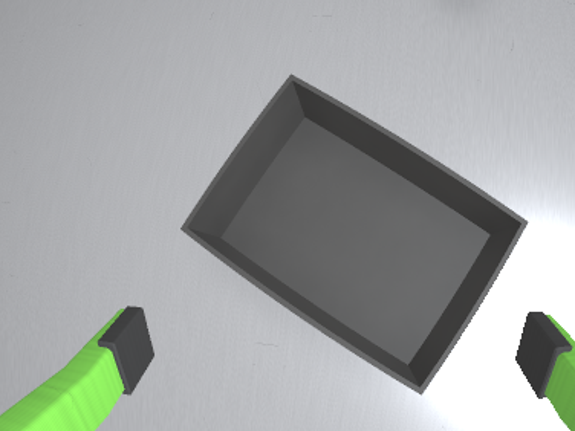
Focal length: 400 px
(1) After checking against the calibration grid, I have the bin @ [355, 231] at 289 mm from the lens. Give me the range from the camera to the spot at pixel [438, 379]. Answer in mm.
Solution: 263 mm
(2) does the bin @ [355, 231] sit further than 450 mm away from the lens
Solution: no
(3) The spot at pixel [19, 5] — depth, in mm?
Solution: 425 mm
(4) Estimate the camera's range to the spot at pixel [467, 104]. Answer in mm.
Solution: 290 mm
